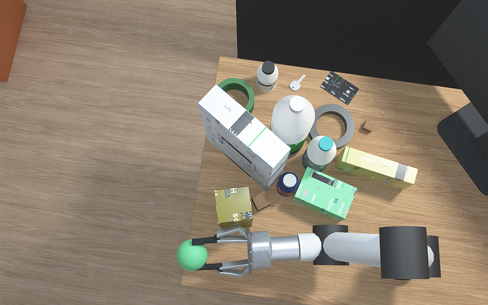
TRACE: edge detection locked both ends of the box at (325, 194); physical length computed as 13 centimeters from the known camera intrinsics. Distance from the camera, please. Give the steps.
True span = 13.0 cm (as stated)
Edge pixels: (299, 183), (350, 205)
Apparent span = √((350 - 299)² + (205 - 183)²) = 56 px
Focal length ≈ 530 px
Depth = focal length × true span / apparent span = 530 × 13.0 / 56 = 123.0 cm
